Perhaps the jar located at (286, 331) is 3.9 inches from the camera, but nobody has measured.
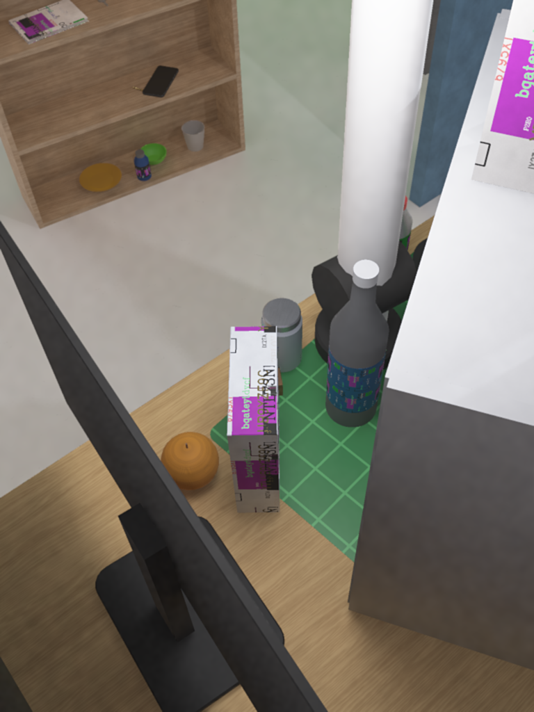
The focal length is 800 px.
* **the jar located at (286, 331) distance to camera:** 44.7 inches
